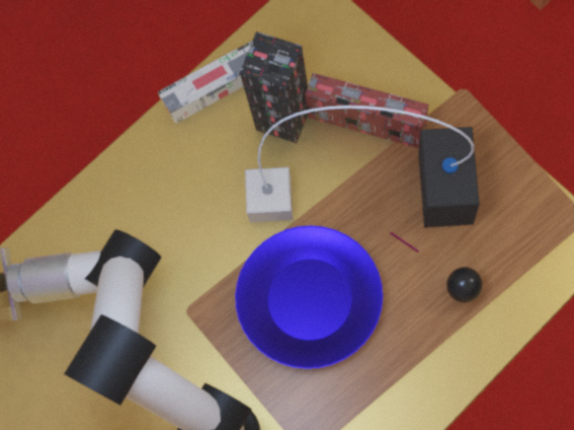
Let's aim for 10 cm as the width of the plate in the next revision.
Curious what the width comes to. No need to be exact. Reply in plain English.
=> The span of the plate from edge to edge is 23 cm.
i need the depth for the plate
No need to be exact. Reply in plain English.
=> The camera depth at the plate is 159 cm.
